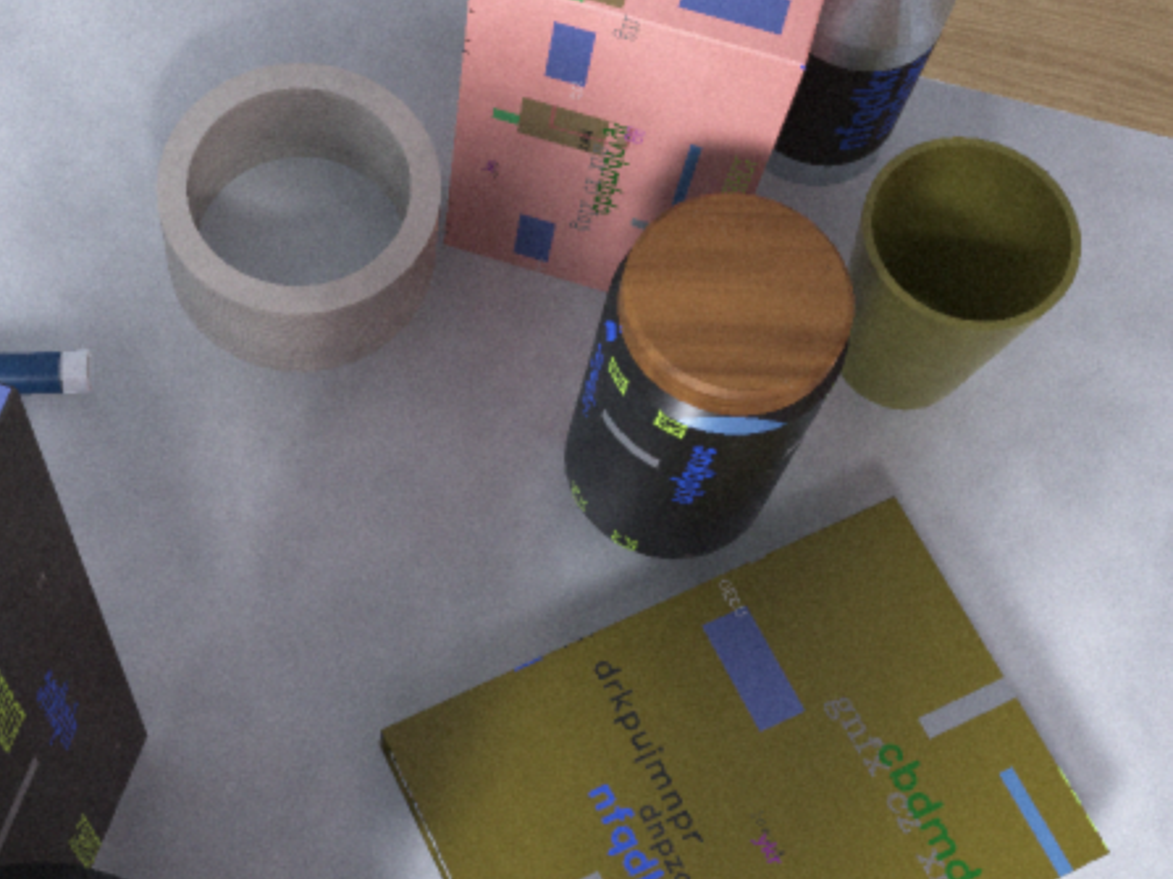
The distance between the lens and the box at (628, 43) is 57.4 cm.
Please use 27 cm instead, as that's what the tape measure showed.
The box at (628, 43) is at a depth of 27 cm.
